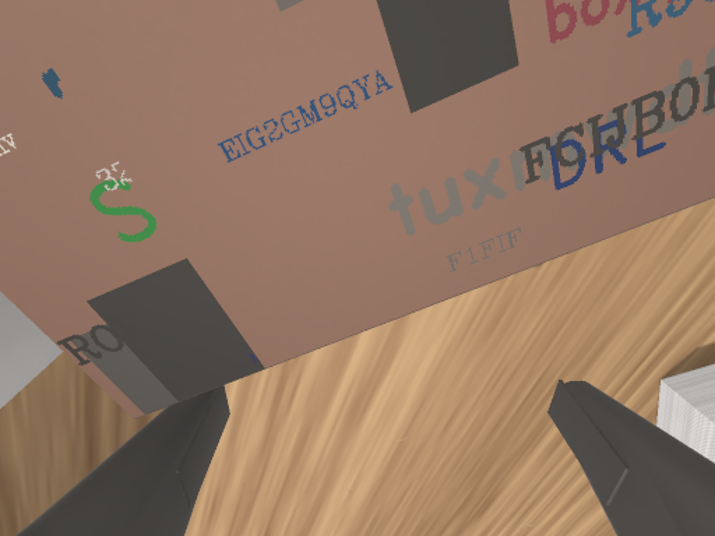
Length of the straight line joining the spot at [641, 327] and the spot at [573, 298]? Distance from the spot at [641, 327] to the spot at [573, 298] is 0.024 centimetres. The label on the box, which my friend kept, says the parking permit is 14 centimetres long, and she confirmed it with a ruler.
I think there's been a mix-up: it looks like 3.6 centimetres, not 0.024 centimetres.
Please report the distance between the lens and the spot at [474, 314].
~12.5 centimetres
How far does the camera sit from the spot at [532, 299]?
~12.4 centimetres
